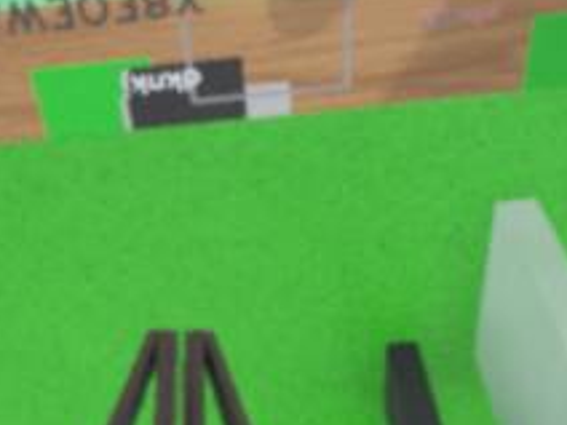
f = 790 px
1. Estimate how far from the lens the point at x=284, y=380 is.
2086 millimeters.
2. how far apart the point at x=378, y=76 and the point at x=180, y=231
1341 millimeters.
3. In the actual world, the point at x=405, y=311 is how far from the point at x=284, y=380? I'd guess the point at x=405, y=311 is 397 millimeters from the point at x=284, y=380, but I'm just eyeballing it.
376 millimeters.
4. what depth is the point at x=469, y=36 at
397 millimeters.
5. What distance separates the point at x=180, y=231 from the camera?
1715 millimeters.
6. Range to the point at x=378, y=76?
407 millimeters.
